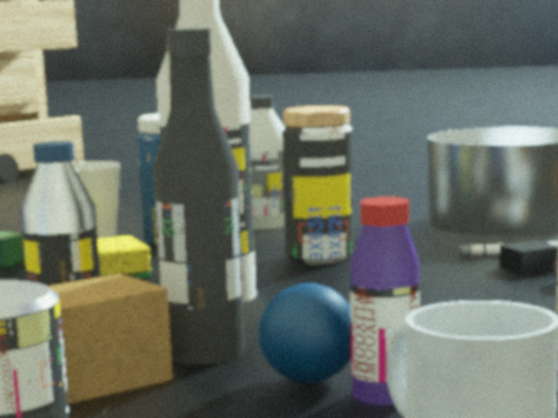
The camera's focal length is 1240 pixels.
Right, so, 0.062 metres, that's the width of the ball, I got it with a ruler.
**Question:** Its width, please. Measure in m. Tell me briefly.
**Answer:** Width-wise, the ball comes in at 0.062 metres.

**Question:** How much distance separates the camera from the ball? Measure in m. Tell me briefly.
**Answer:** Measured from the camera, the ball is 0.826 metres away.

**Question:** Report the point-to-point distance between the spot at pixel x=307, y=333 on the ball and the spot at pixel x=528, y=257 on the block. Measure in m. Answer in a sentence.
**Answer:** The direct distance between the spot at pixel x=307, y=333 on the ball and the spot at pixel x=528, y=257 on the block works out to 0.414 metres.

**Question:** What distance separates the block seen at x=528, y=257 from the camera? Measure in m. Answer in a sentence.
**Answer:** The camera is separated from the block seen at x=528, y=257 by 1.165 metres.

